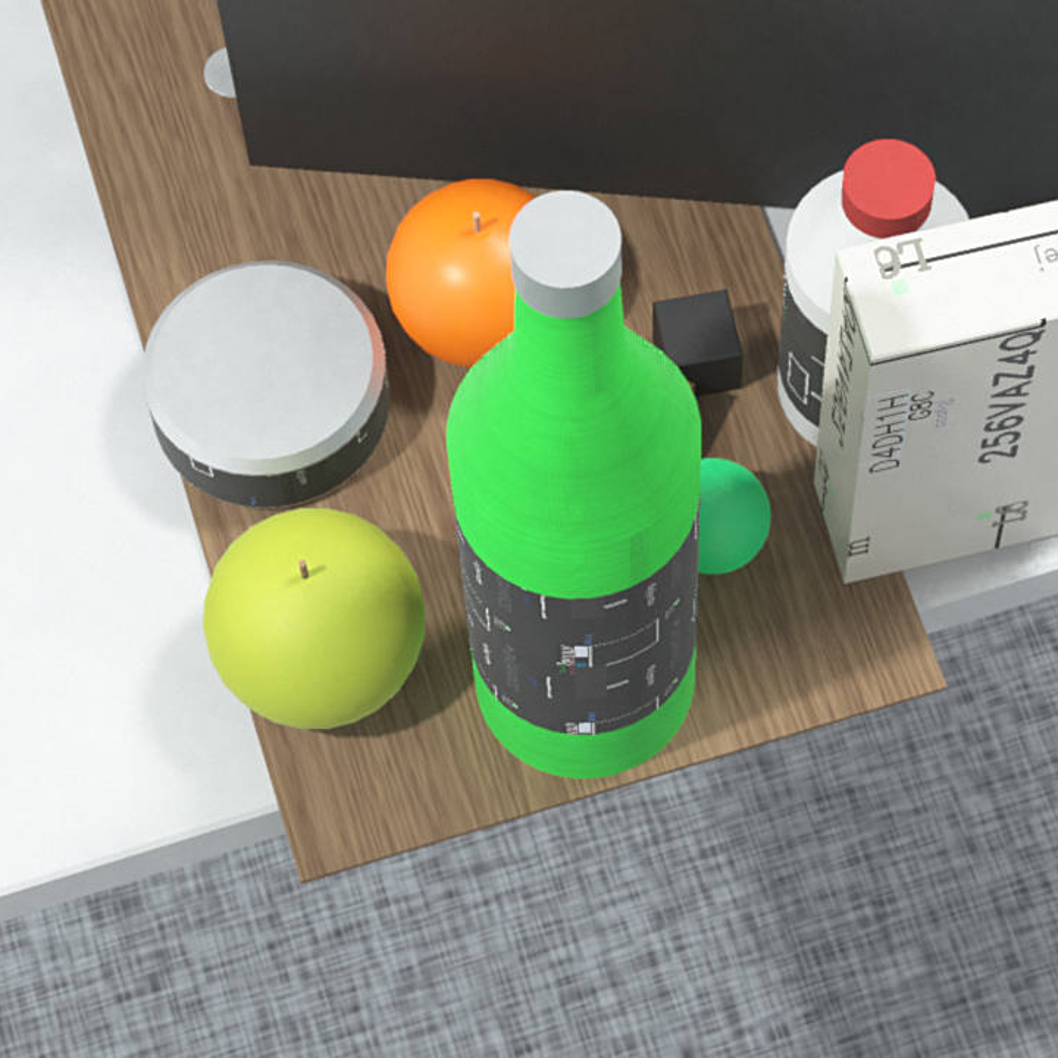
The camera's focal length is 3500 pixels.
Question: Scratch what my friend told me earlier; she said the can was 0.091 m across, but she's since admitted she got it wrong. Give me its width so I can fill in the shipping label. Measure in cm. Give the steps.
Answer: Depth ≈ 122.0 cm
Opposite edges: (149, 413), (383, 355)
Apparent size = √((383 - 149)² + (413 - 355)²) = 241 px
Real size = depth × apparent size / focal length = 122.0 × 241 / 3500 = 8.4 cm
